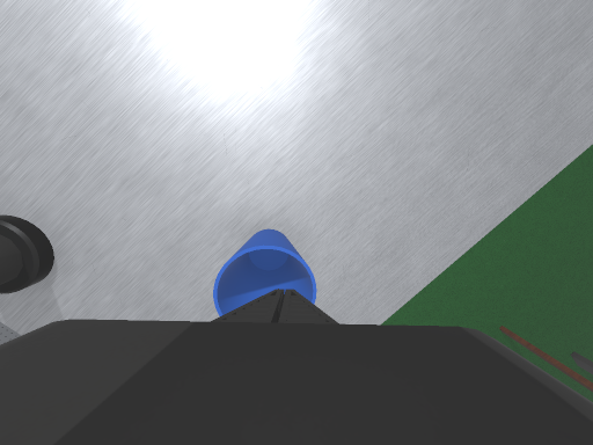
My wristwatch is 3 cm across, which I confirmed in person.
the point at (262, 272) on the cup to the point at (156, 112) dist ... 22.5 cm
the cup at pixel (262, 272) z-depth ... 28 cm
